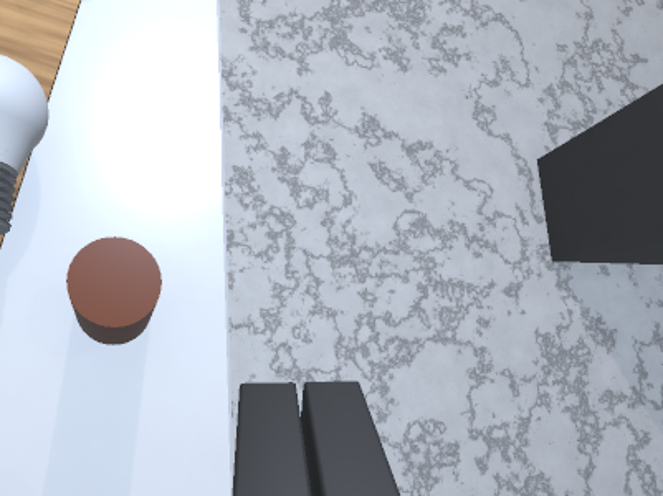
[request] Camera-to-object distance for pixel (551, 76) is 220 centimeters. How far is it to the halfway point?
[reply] 110 centimeters
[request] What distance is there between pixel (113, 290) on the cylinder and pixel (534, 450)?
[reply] ~174.1 centimeters
